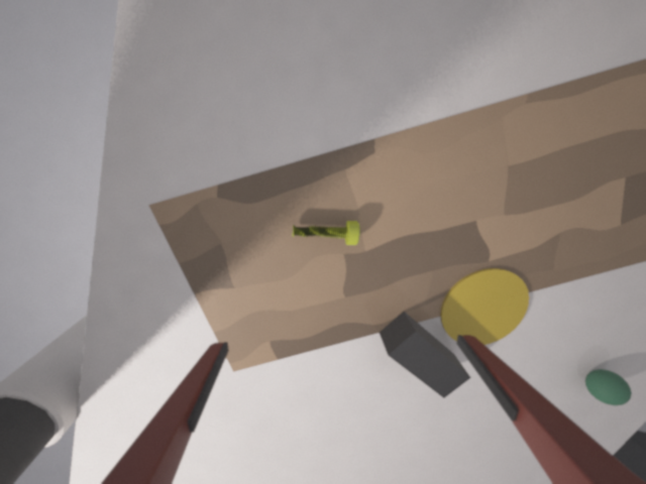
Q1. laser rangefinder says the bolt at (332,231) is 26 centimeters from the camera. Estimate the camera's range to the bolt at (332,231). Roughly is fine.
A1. 26 centimeters

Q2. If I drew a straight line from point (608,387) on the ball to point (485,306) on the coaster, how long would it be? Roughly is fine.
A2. Approx. 19 centimeters

